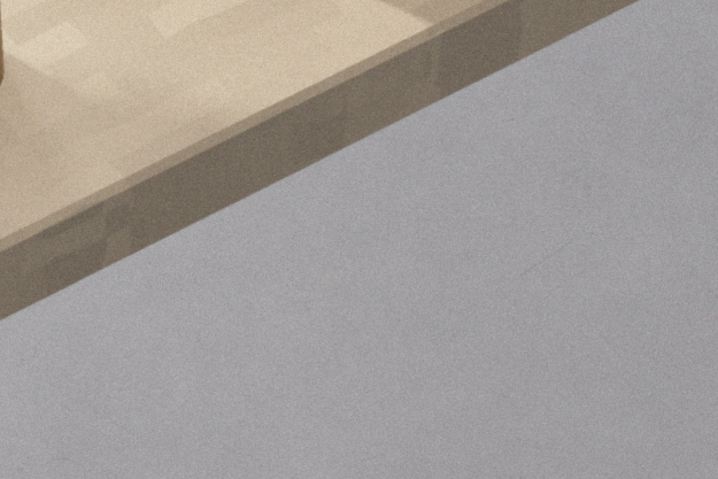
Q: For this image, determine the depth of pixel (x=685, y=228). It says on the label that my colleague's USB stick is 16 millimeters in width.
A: approx. 2146 millimeters
